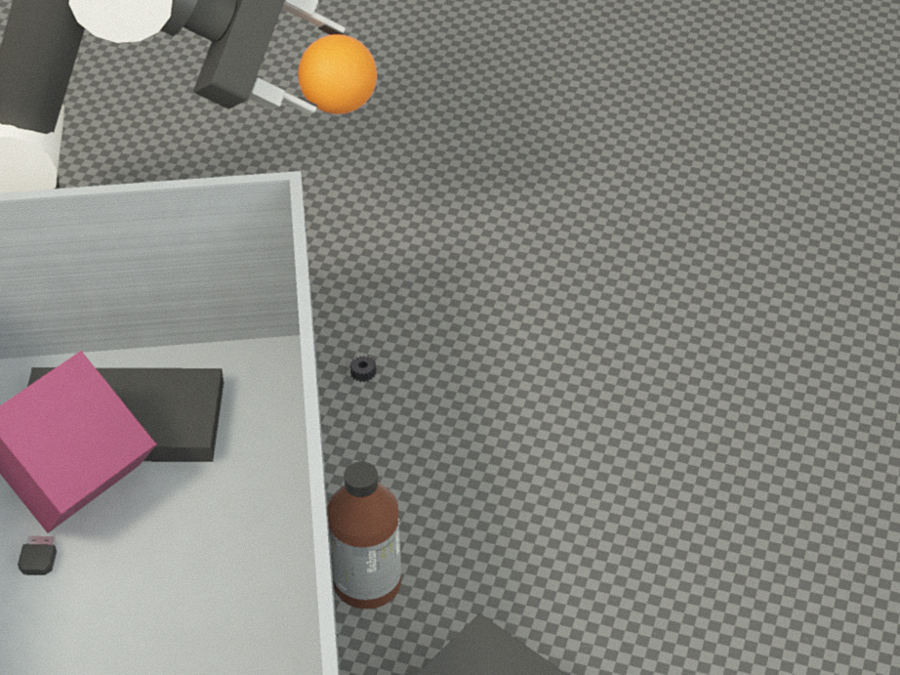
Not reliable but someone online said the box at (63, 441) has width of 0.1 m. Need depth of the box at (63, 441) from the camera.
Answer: 1.68 m.
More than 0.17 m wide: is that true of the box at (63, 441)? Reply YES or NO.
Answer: NO.
